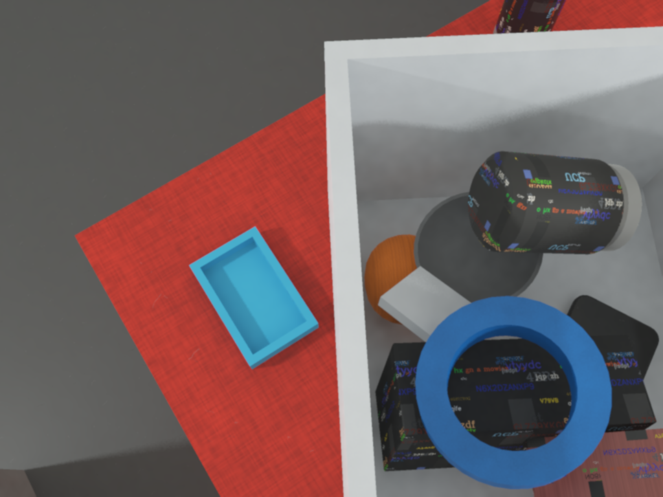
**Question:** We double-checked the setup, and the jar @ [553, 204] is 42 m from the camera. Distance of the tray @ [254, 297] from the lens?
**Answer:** 58.2 centimetres

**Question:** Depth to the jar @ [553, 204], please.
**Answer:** That 42 m doesn't fit this picture. I'd estimate 42.4 centimetres.

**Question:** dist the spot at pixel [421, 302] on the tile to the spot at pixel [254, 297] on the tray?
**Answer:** 17.2 centimetres

